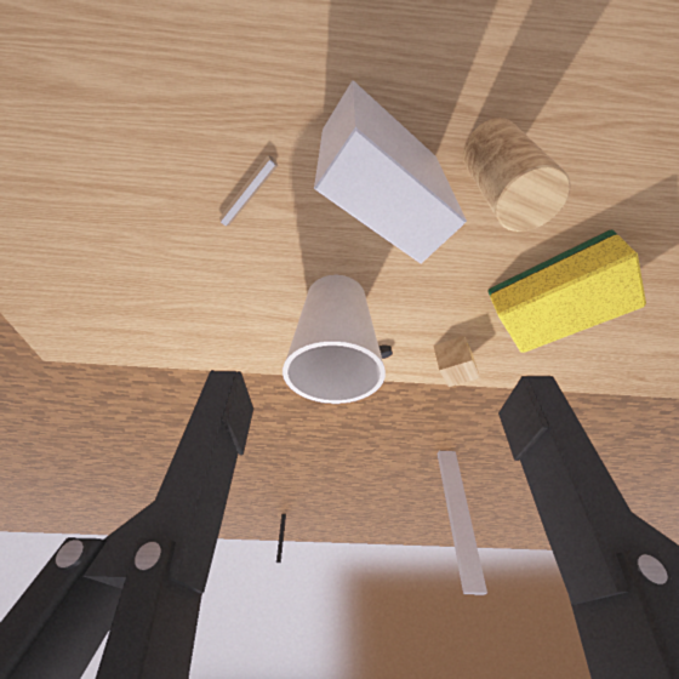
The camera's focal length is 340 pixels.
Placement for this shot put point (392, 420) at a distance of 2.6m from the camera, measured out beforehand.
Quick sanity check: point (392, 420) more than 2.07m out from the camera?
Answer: Yes.
